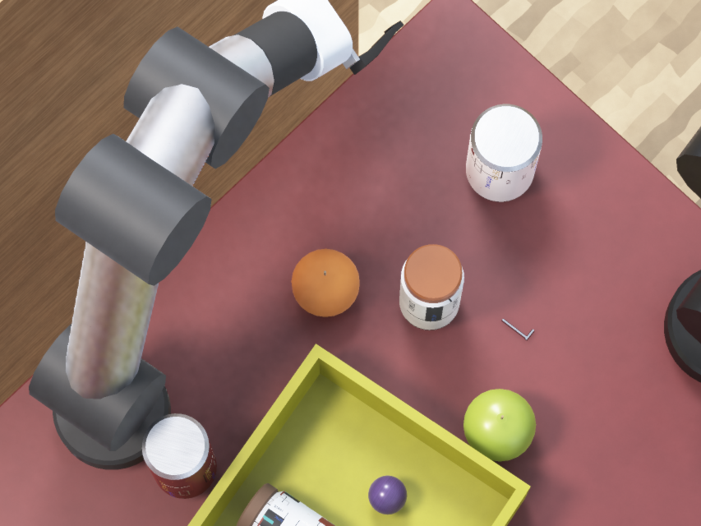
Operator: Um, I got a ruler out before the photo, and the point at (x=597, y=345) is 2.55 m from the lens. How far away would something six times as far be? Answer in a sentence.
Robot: That comes to 15.3 m.
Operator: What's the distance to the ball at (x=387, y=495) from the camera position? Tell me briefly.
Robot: 2.45 m from the camera.
